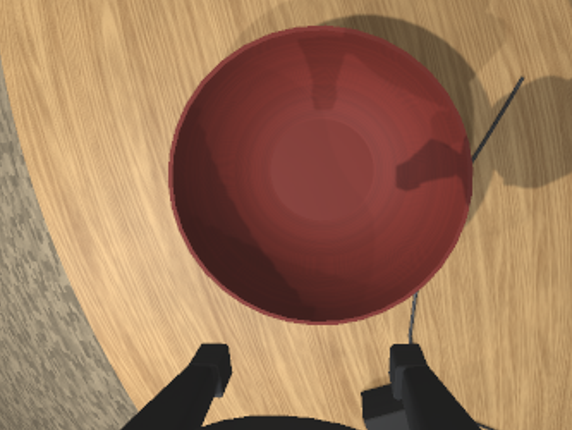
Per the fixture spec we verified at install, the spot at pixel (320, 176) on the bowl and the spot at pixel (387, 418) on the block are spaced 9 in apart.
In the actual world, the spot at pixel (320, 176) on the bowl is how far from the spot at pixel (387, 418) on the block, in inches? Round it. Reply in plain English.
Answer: 9 in
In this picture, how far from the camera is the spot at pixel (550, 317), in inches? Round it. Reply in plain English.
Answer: That's 13 in.
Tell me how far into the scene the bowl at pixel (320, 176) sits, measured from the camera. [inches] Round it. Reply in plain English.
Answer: 13 in.
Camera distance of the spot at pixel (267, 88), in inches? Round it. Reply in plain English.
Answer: 11 in from the camera.
